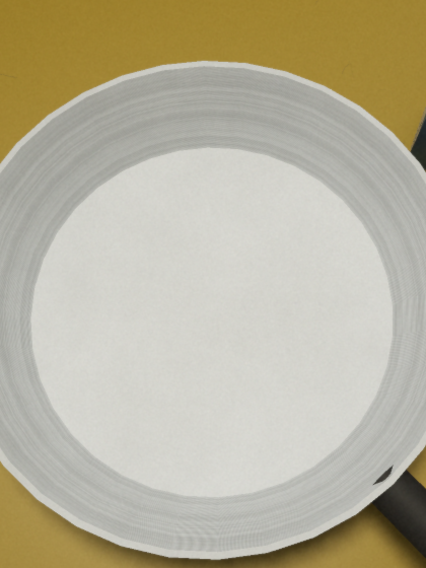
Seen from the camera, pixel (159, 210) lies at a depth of 16.4 inches.
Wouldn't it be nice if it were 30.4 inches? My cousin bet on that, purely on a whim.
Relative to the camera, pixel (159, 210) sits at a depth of 16.4 inches.
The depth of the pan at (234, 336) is 15.5 inches.
